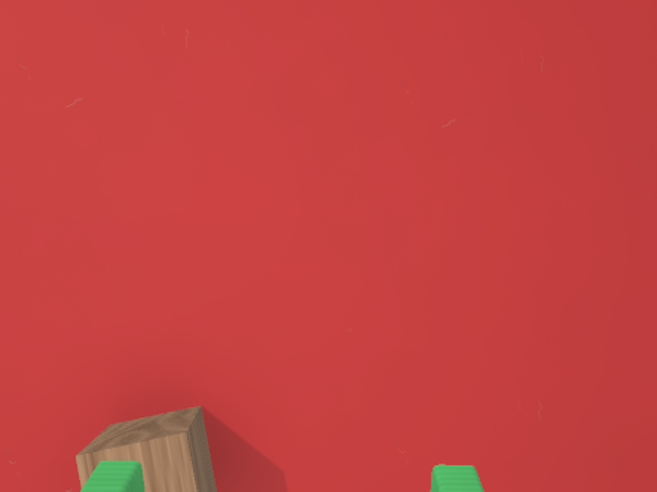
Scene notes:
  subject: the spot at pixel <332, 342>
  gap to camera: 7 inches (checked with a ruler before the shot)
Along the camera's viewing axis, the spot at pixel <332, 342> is 7 inches out.
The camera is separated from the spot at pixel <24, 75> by 6.8 inches.
